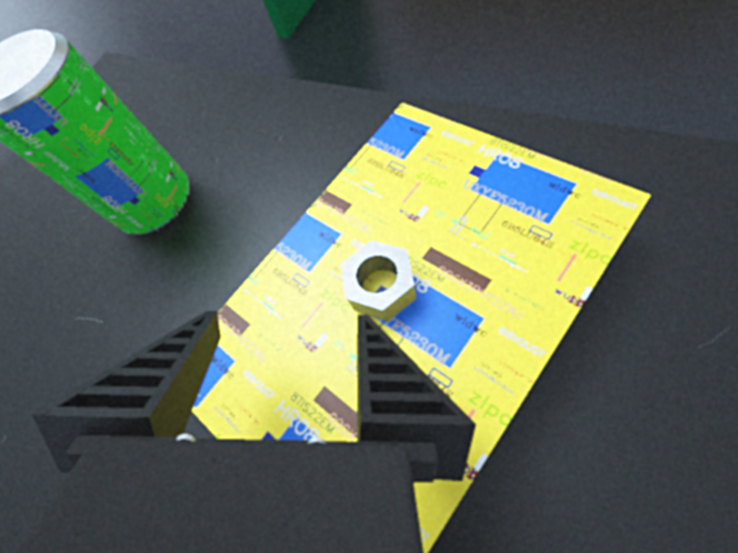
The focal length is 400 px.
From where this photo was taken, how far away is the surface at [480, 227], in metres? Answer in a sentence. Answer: The camera is separated from the surface at [480, 227] by 0.21 meters.
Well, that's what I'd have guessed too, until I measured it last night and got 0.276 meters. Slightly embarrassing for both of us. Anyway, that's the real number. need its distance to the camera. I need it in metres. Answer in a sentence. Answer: Measured from the camera, the surface at [480, 227] is 0.276 meters away.
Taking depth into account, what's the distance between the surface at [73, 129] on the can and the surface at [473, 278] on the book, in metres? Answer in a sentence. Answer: The Euclidean distance from the surface at [73, 129] on the can to the surface at [473, 278] on the book measures 0.303 meters.
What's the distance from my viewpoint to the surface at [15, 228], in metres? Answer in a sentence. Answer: The range from the camera to the surface at [15, 228] is 0.431 meters.
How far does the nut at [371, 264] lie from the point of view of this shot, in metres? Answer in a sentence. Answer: The nut at [371, 264] sits 0.265 meters from the camera.
